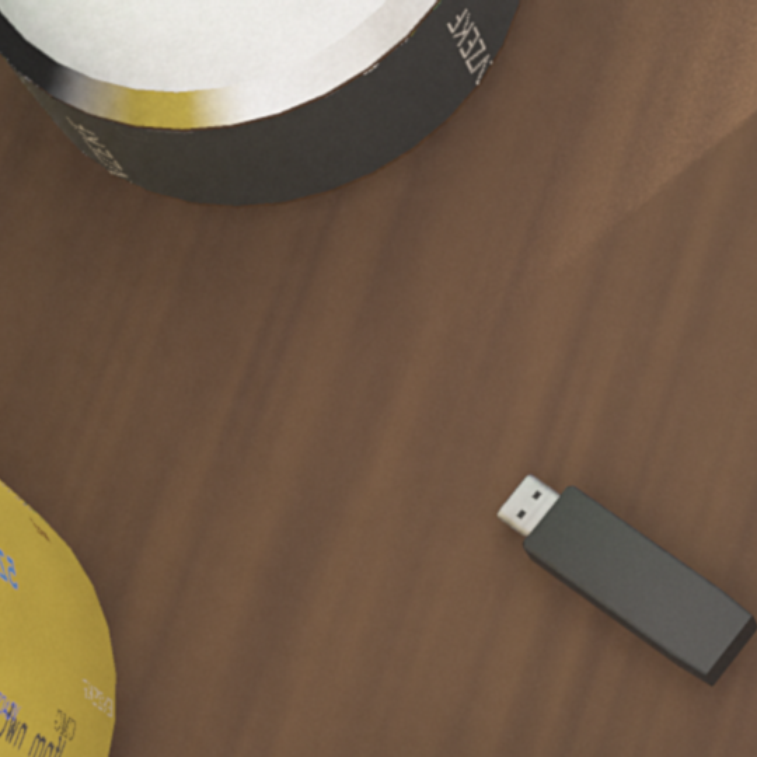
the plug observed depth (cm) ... 41.4
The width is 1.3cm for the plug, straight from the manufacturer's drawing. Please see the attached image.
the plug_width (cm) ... 1.3
